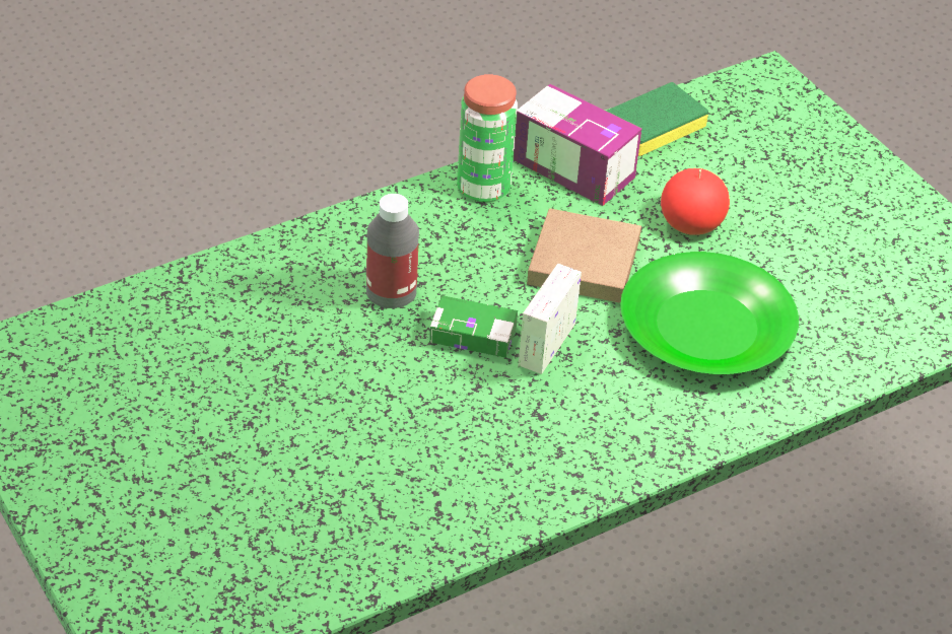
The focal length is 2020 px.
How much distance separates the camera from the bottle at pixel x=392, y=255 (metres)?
Roughly 2.11 m.
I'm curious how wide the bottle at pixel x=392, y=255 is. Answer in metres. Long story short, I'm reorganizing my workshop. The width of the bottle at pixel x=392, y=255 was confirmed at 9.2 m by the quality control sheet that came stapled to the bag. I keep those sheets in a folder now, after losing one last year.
Roughly 0.05 m. The 9.2 m figure must have the wrong number or unit.
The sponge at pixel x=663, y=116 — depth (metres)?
That's 2.37 m.
